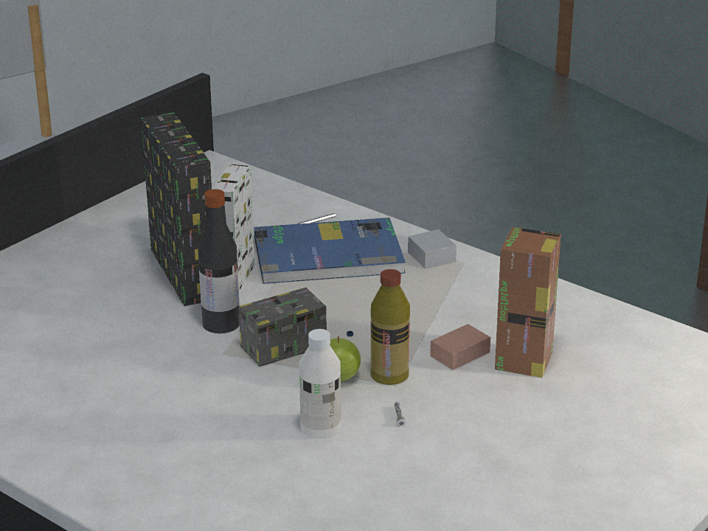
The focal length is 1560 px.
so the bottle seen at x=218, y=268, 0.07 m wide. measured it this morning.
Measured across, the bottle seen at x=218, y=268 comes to 0.07 m.
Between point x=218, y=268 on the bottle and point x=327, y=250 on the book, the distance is 0.35 m.
